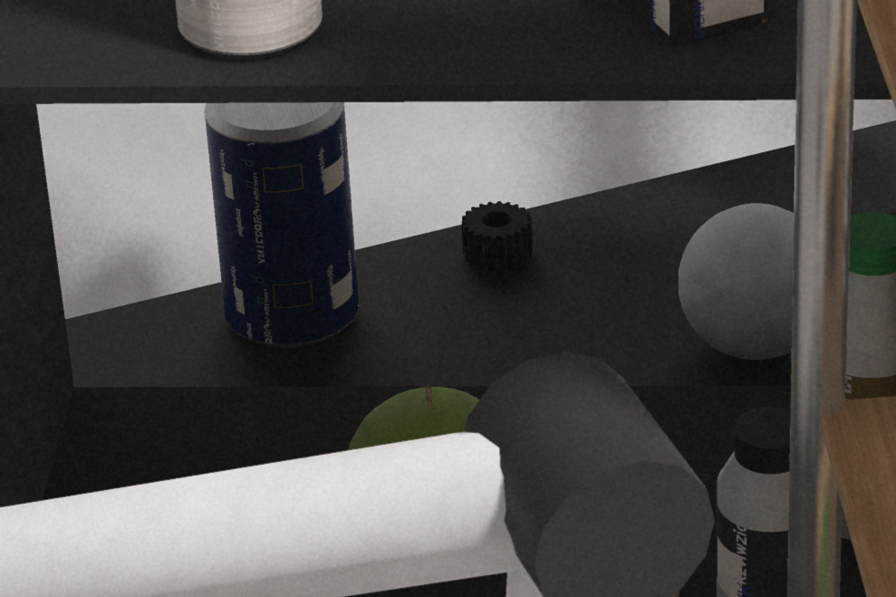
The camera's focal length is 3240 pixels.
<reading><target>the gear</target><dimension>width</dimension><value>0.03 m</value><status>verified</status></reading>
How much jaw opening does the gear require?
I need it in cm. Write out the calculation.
Real size ≈ 3.0 cm (your figure)
So the width is 3.0 cm.
